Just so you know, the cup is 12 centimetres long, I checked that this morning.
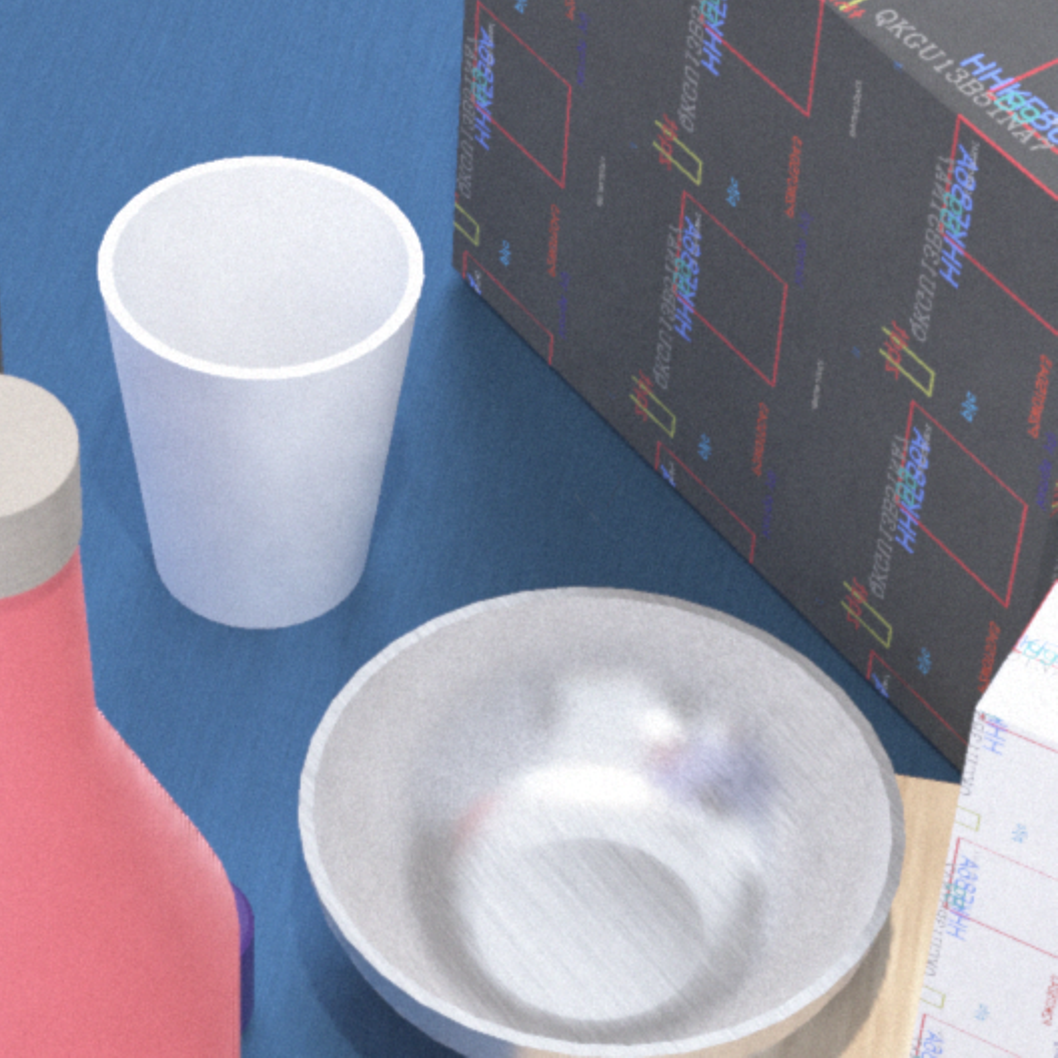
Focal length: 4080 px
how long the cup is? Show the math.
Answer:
Actual span = 12.0 cm (from the question)
Answer: 12.0 cm
